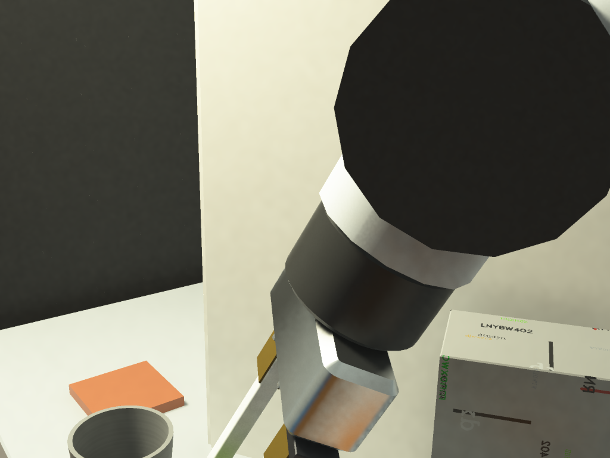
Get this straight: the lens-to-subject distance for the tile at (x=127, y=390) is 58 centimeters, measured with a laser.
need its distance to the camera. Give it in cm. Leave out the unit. 58
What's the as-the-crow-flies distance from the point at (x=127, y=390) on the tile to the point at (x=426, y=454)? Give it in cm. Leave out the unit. 22.8
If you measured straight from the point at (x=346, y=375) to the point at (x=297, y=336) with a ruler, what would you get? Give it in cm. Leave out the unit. 3.4
